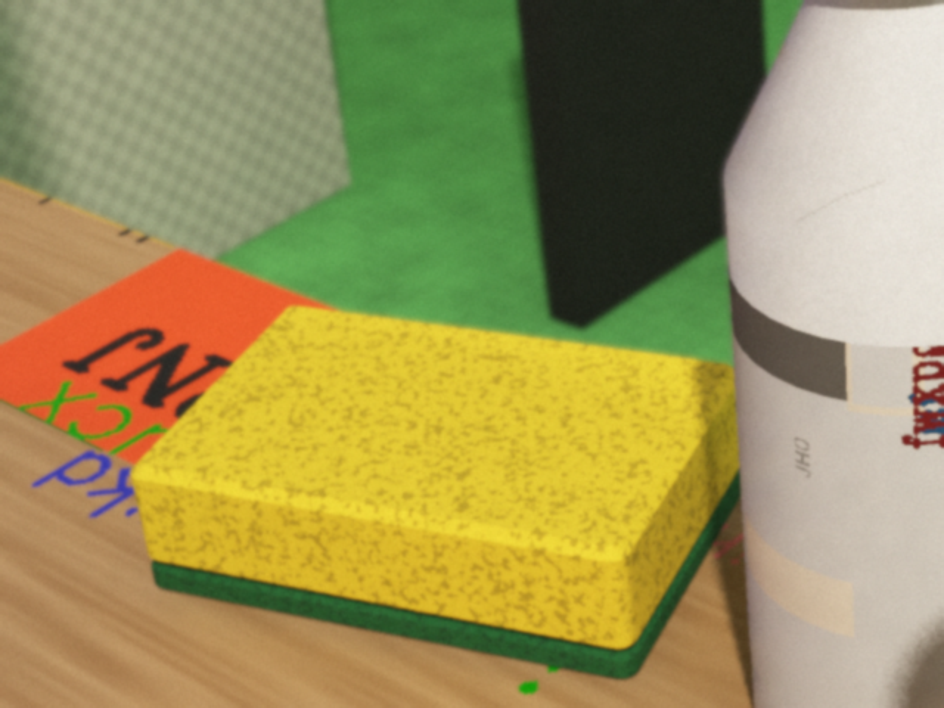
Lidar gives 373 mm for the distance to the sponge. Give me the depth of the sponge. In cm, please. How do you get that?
Depth ≈ 37.3 cm (your figure)
There's nothing to calculate: the depth is 37.3 cm.
